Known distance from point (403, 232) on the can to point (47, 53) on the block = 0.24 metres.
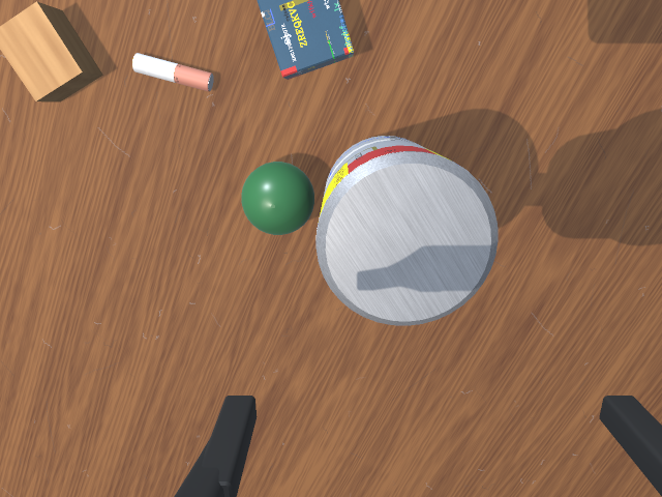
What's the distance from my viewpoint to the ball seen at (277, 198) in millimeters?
approx. 272 mm
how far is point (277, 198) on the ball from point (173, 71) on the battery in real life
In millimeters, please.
approx. 106 mm
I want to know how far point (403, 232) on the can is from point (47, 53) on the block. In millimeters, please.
240 mm
